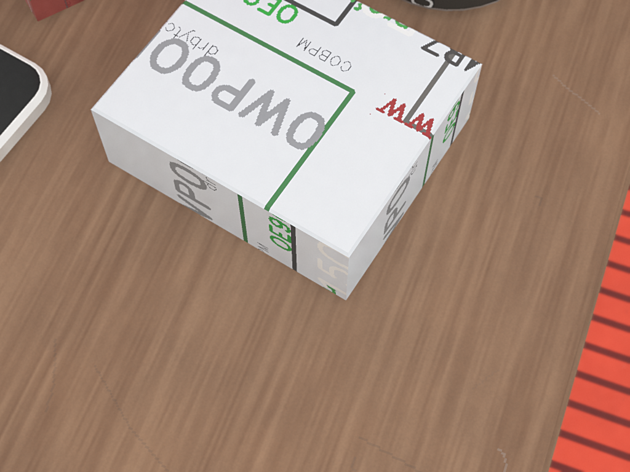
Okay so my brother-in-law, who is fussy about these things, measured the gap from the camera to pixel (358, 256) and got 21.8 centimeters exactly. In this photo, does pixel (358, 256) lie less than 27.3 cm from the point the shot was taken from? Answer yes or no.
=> yes
